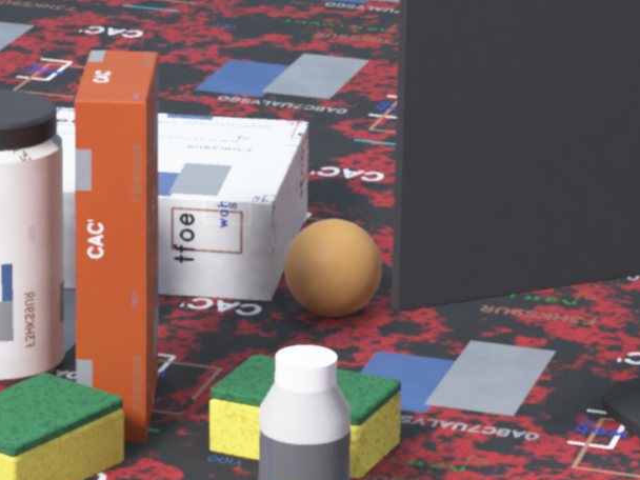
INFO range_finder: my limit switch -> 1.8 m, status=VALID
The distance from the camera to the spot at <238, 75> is 2.42 m.
